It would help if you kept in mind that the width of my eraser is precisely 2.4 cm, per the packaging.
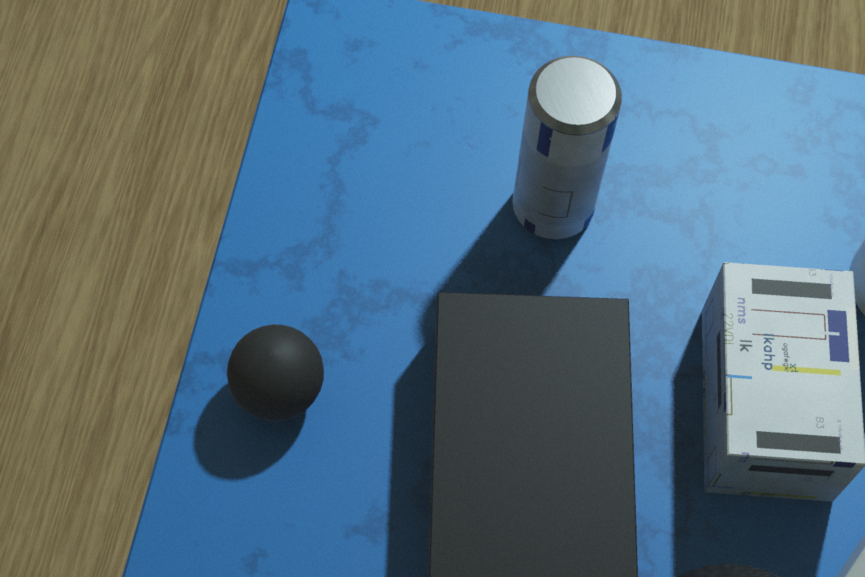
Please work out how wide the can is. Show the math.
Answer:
Distance ~ 83.9 cm
Opposite edges: (521, 137), (607, 158)
Size in the image = sqrt((607 - 521)**2 + (158 - 137)**2) = 89 px
Focal length ~ 1440 px
Physical size = distance * size in the image / focal length = 83.9 * 89 / 1440 = 5.2 cm
